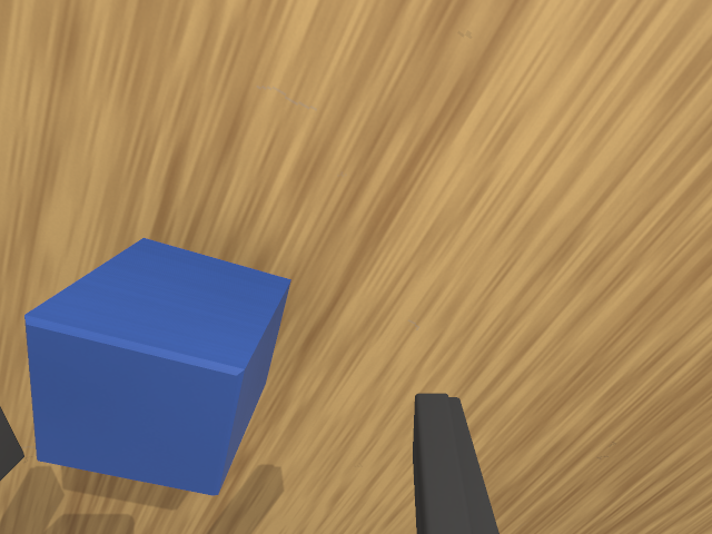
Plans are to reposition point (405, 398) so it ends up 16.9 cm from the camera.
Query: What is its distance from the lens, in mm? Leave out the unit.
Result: 156
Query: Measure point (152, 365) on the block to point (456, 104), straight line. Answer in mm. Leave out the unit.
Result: 100
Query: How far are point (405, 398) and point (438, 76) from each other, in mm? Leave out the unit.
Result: 114
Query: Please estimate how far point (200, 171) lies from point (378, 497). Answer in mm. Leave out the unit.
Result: 156
